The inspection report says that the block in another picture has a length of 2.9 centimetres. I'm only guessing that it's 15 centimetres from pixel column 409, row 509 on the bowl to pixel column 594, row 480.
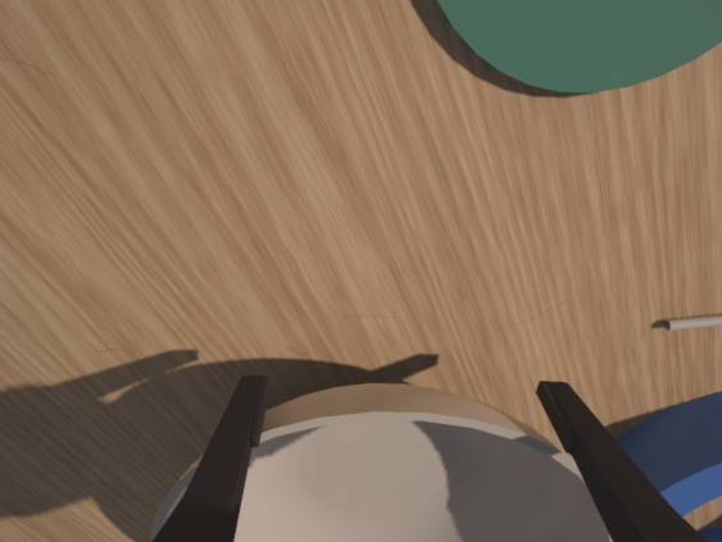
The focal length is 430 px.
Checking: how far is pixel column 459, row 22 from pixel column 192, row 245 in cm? About 9.3 centimetres.
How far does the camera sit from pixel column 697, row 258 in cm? About 13.8 centimetres.
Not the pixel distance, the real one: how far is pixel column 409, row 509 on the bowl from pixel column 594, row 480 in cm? About 11.2 centimetres.
